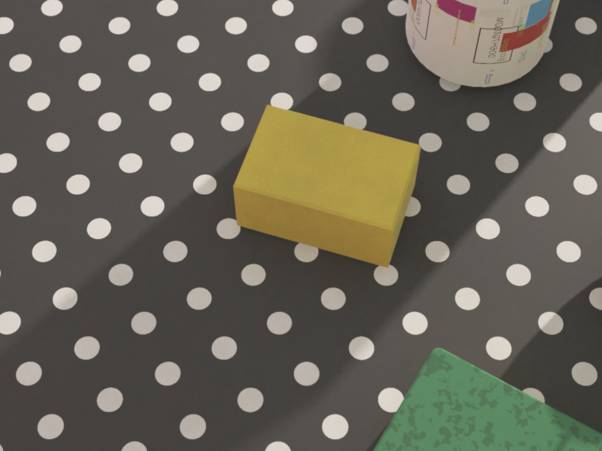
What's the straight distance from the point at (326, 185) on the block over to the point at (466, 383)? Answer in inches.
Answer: ~3.8 inches
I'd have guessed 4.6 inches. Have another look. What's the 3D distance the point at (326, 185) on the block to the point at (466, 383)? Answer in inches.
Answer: ~3.8 inches
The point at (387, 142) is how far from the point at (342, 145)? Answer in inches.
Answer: Just about 0.7 inches.
